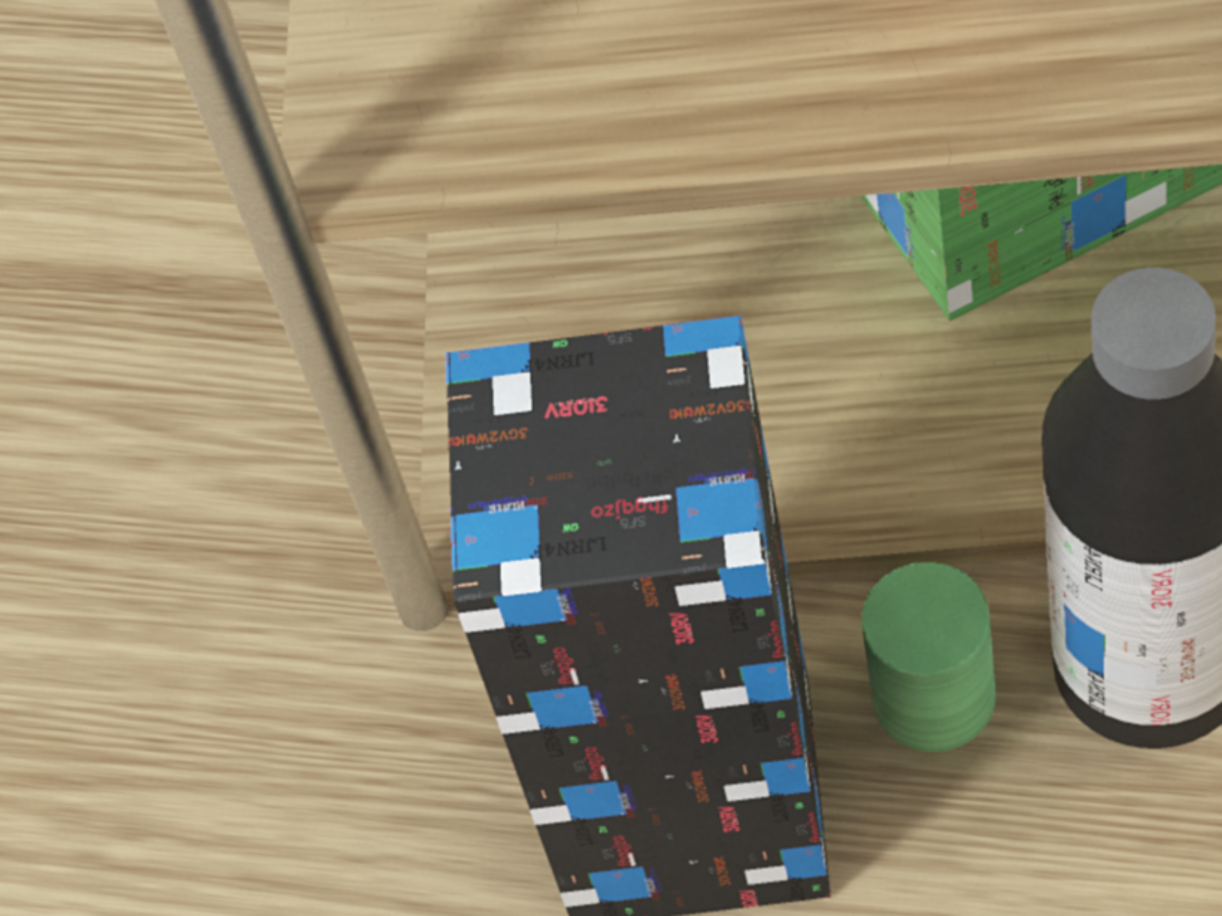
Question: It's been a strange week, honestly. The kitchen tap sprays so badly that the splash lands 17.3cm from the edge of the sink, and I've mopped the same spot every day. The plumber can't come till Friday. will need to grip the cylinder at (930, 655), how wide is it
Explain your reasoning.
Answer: Distance from the camera ≈ 87.2 cm
Endpoints: (867, 663), (991, 650)
Size in the image = sqrt((991 - 867)^2 + (663 - 650)^2) = 125 px
Focal length ≈ 3190 px
Physical size = distance from the camera * size in the image / focal length = 87.2 * 125 / 3190 = 3.4 cm
